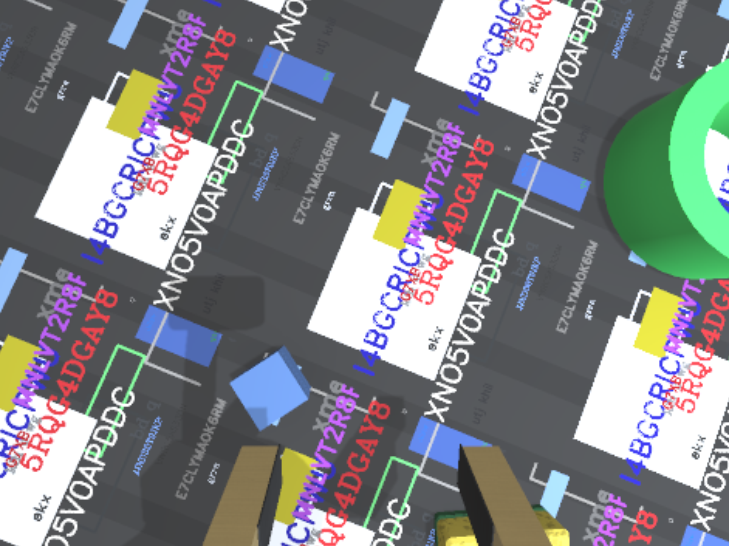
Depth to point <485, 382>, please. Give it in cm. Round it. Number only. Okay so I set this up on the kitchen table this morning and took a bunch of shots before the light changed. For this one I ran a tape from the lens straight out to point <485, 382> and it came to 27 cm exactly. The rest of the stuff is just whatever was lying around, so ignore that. 27
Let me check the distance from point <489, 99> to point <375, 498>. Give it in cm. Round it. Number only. 27
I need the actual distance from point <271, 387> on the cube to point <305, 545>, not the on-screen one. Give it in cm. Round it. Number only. 11
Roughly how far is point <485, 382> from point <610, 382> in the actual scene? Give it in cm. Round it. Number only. 8
